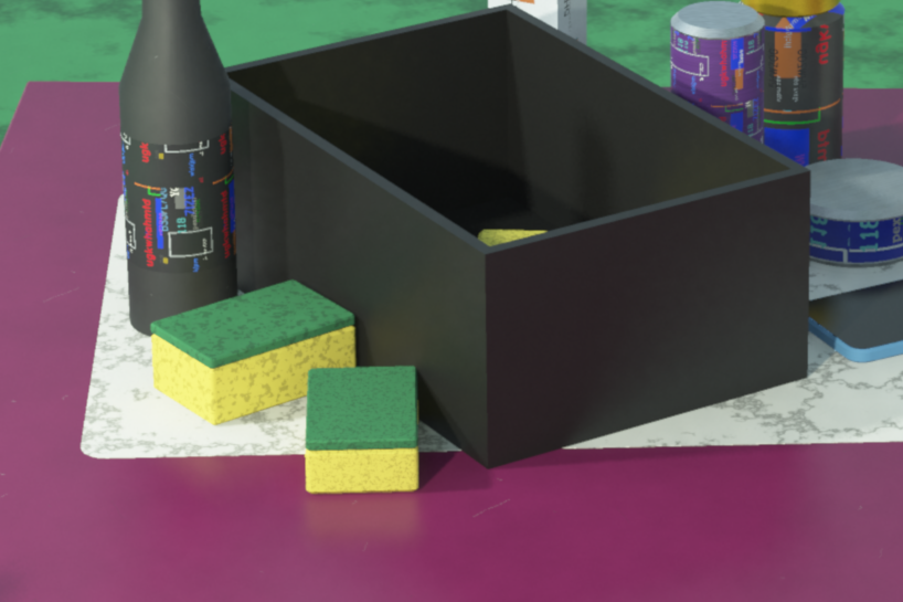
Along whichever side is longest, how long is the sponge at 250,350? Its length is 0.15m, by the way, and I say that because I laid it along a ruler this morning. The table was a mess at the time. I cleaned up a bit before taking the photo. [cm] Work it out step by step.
Actual size ≈ 15.0 cm (your figure)
So the length is 15.0 cm.
